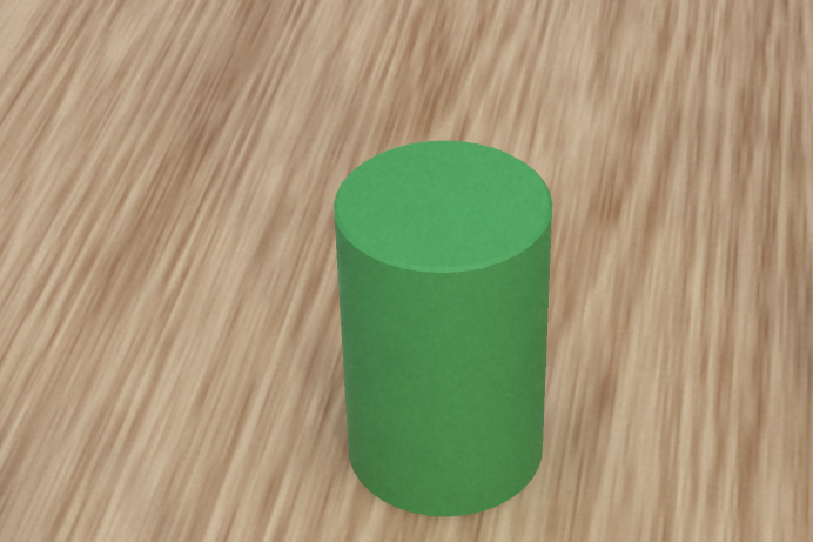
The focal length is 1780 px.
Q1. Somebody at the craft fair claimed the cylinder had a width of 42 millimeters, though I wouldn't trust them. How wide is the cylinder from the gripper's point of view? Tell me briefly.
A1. Maybe 54 millimeters.

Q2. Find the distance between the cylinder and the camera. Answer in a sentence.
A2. I'd say 444 millimeters.

